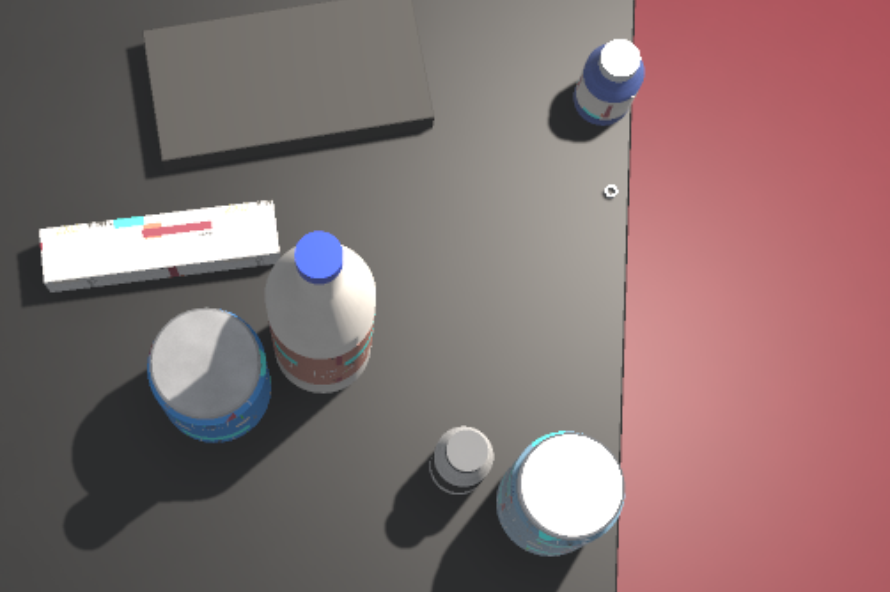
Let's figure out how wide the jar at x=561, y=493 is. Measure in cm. ~7.7 cm
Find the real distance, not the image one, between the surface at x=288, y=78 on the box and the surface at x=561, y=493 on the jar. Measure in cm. ~40.8 cm
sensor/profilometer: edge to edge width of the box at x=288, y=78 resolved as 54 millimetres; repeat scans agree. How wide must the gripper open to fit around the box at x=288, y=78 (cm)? 5.4 cm
